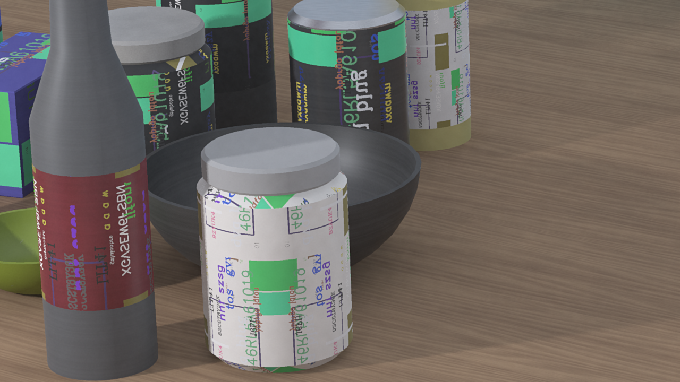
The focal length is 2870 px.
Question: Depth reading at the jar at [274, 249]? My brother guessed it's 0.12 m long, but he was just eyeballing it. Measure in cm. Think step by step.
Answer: Actual size: about 13.3 cm
Edges: (268, 127), (282, 372)
Size in the image = sqrt((282 - 268)^2 + (372 - 127)^2) = 245 px
Depth = focal length * actual size / size in the image = 2870 * 13.3 / 245 = 155.8 cm
